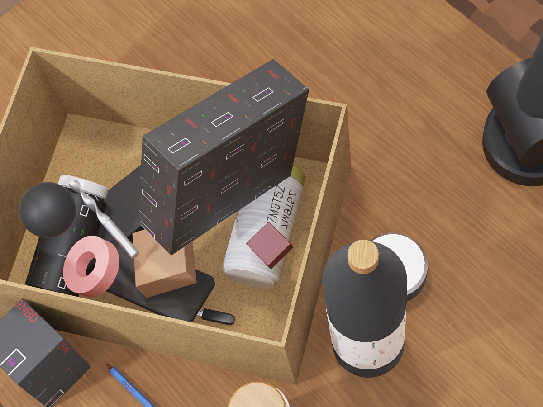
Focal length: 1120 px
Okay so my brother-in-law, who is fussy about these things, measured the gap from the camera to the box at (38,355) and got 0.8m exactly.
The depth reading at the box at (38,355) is 0.8m.
